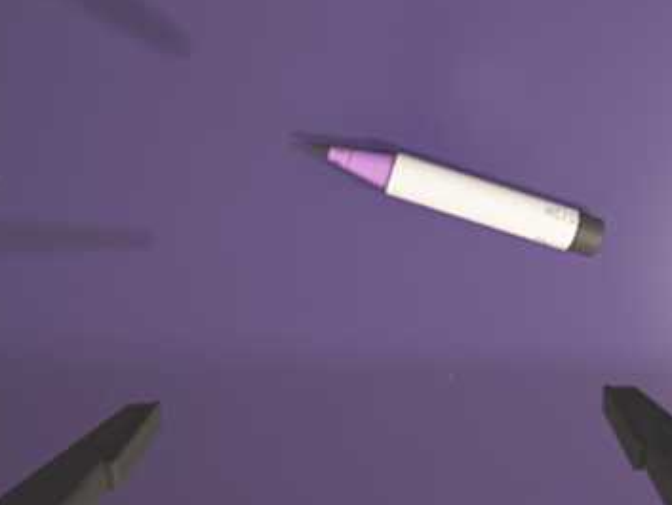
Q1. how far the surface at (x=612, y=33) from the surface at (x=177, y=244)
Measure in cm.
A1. 18.7 cm.

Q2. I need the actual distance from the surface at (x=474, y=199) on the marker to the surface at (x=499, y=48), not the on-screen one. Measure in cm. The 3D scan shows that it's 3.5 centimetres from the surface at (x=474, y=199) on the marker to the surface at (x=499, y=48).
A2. 3.5 cm.

